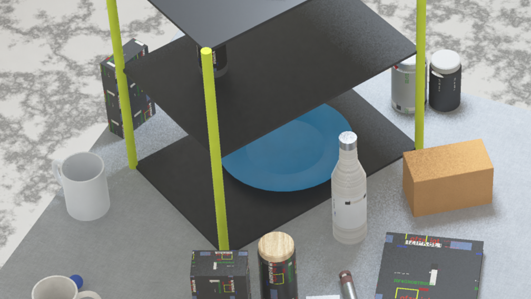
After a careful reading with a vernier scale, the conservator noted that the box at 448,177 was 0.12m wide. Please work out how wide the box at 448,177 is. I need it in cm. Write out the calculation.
True size: about 12.0 cm (as stated)
There's nothing to calculate: the width is 12.0 cm.
